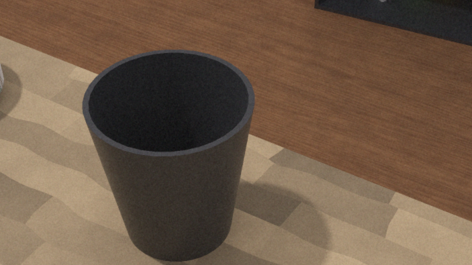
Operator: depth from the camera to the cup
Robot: About 17.4 inches.
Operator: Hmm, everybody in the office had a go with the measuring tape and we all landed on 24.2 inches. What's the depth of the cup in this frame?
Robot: 24.2 inches.
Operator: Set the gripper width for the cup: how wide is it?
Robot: About 4.1 inches.
